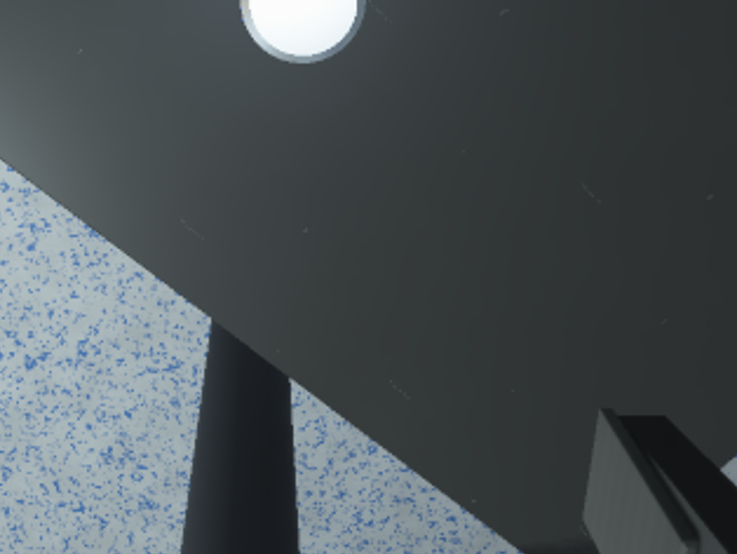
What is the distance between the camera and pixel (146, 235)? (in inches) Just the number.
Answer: 20.2
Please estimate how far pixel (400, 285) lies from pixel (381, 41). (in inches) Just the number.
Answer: 6.1
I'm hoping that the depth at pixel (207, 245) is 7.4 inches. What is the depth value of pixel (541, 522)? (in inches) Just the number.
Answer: 24.8
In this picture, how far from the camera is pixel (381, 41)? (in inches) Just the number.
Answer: 19
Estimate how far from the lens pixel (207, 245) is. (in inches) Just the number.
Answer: 20.5
